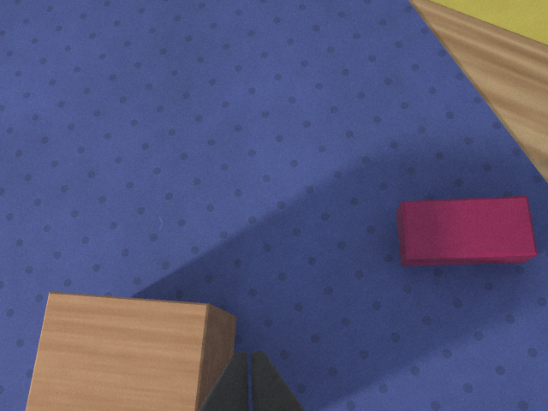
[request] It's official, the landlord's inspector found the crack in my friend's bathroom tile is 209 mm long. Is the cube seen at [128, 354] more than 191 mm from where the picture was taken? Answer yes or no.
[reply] No
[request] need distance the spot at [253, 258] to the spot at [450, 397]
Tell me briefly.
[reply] Close to 89 mm.
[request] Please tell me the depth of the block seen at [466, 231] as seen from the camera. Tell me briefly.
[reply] The block seen at [466, 231] sits about 185 mm away.
